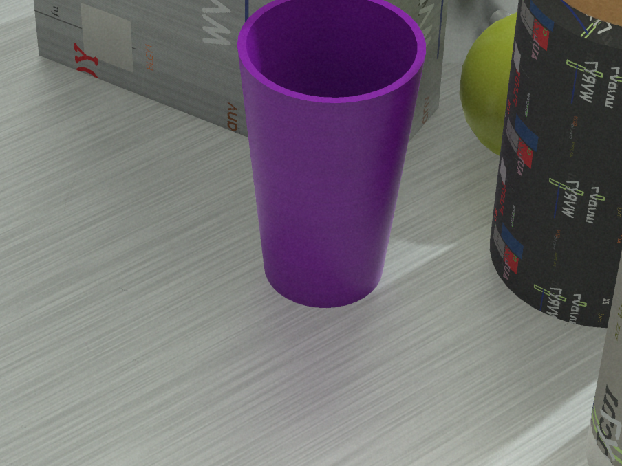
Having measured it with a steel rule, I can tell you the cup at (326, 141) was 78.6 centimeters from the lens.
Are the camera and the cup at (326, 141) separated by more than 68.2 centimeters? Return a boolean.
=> true
